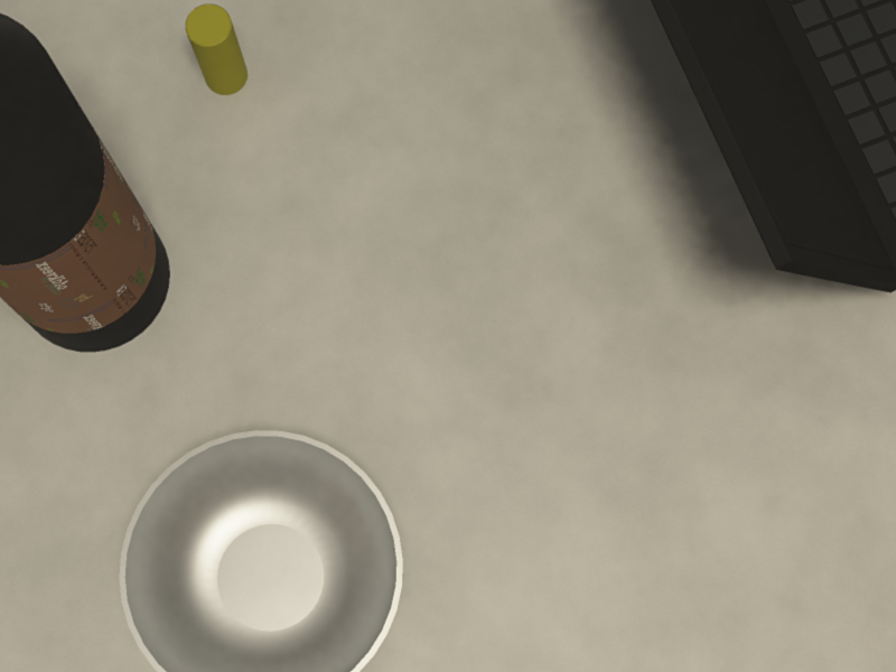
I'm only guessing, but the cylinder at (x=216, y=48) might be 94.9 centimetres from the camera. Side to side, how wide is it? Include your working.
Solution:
Distance from the camera ≈ 79.5 cm
Endpoints: (196, 56), (238, 42)
Size in pixels = √((238 - 196)² + (56 - 42)²) = 44 px
Focal length ≈ 1450 px
True size = distance from the camera · size in pixels / focal length = 79.5 · 44 / 1450 = 2.4 cm
